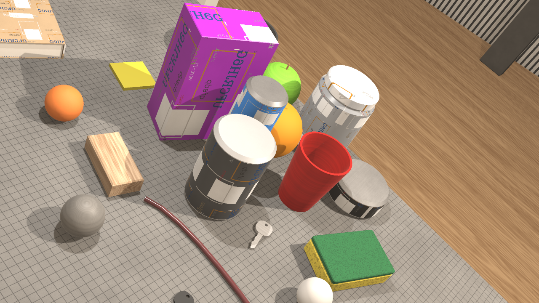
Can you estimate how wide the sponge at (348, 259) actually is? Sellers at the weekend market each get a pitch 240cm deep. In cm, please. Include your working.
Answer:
Distance ≈ 64.9 cm
Endpoints: (344, 232), (354, 287)
Size in pixels = √((354 - 344)² + (287 - 232)²) = 56 px
Focal length ≈ 540 px
Physical size = distance × size in pixels / focal length = 64.9 × 56 / 540 = 6.7 cm
